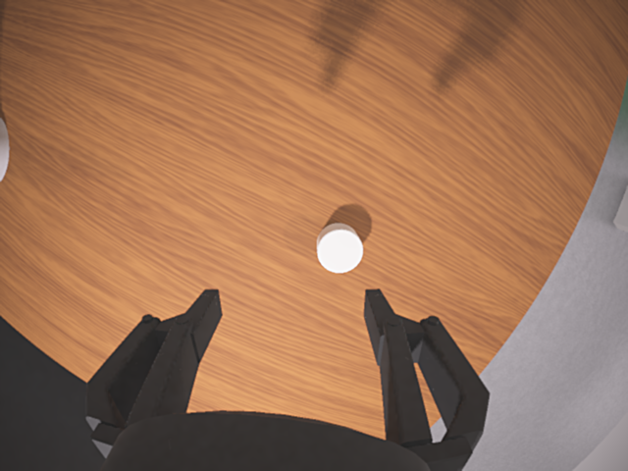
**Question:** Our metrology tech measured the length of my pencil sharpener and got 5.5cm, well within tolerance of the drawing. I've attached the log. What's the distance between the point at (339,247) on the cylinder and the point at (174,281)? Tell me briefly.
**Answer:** They're about 16.1cm apart.

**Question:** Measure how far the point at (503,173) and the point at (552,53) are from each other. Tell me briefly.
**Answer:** Estimated: 15.7cm.

